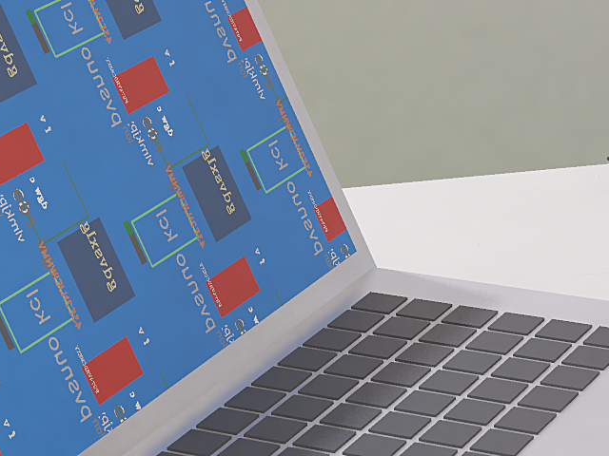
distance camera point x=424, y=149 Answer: 3589 mm
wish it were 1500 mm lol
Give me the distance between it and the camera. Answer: 3589 mm
